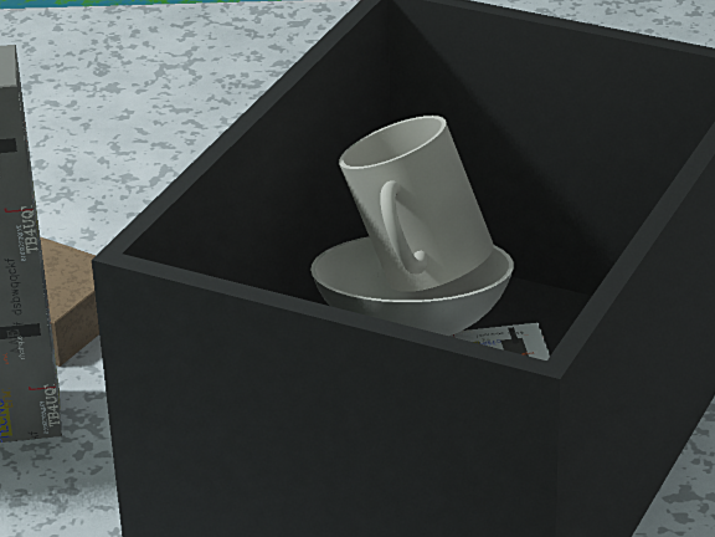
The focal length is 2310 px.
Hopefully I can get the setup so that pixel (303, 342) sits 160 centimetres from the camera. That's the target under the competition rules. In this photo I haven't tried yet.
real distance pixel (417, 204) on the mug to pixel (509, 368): 27 centimetres
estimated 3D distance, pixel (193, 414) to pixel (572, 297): 41 centimetres
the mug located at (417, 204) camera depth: 152 centimetres
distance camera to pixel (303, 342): 134 centimetres
